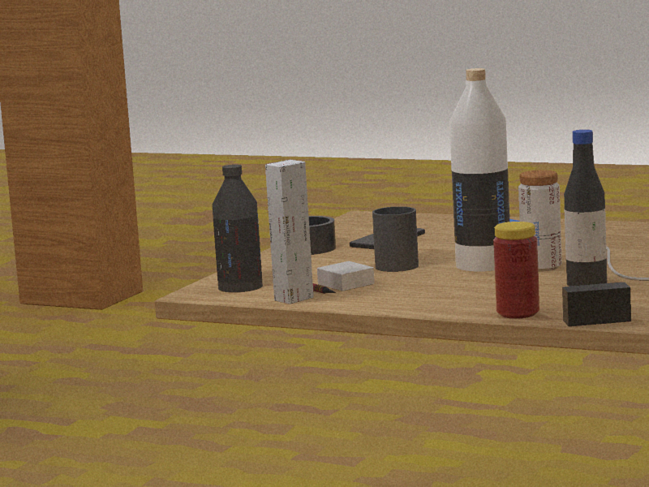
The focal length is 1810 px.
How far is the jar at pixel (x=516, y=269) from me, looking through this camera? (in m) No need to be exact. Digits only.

2.5

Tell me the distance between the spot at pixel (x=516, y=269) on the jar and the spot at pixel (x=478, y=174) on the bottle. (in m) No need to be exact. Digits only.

0.3

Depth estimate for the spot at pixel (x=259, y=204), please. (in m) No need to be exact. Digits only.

7.1

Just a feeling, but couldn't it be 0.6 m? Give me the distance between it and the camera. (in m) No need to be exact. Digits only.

7.1

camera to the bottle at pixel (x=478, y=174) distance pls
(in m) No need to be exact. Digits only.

2.8

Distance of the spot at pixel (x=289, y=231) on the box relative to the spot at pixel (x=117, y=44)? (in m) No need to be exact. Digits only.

3

